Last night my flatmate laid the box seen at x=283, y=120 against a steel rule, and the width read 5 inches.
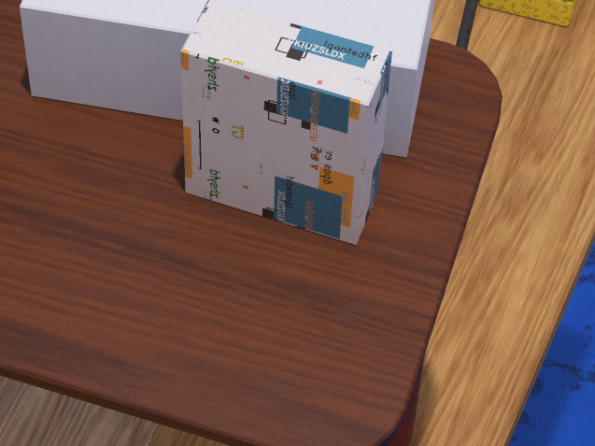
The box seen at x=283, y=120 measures 5 inches across.
